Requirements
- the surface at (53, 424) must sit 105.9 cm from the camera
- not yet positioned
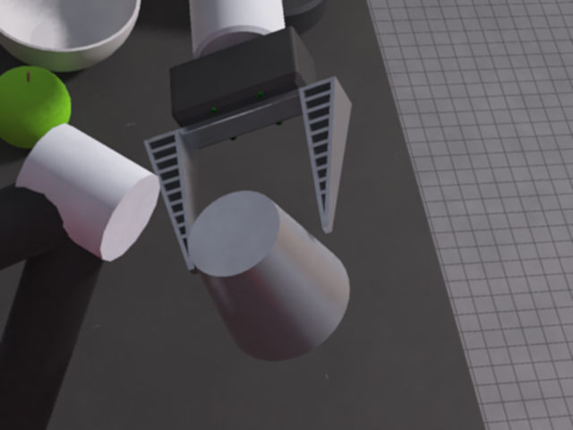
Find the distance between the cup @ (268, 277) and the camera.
93.1 cm
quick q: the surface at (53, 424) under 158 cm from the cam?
Yes
